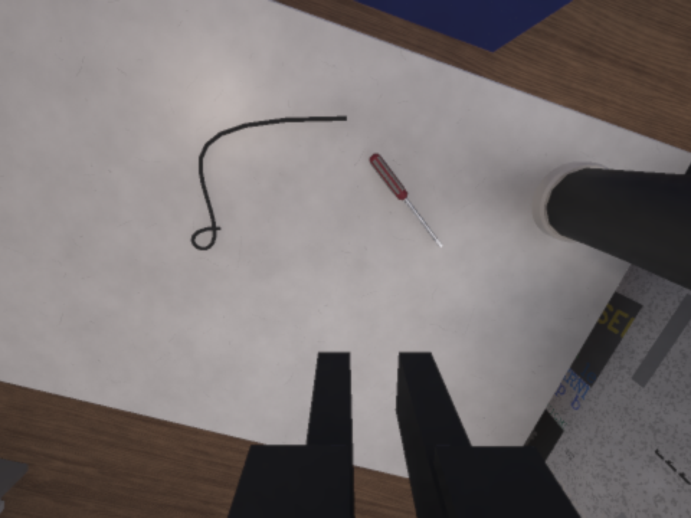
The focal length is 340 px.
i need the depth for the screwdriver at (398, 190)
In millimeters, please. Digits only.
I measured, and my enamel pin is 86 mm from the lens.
382
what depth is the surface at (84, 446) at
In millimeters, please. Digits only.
1591
